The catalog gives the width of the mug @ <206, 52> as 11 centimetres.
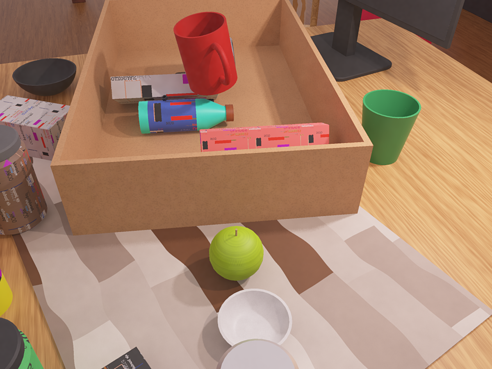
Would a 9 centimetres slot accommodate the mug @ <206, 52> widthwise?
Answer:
No
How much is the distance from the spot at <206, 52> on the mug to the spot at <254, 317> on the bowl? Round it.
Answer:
Around 55 centimetres
